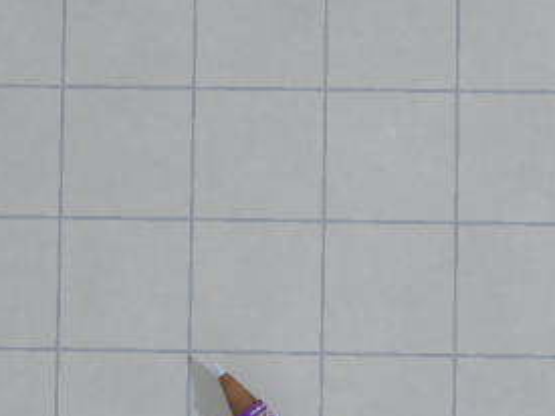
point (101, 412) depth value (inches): 16.8
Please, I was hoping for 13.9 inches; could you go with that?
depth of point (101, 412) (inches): 16.8
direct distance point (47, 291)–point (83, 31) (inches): 3.9
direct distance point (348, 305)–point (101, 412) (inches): 3.9
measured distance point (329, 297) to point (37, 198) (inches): 4.6
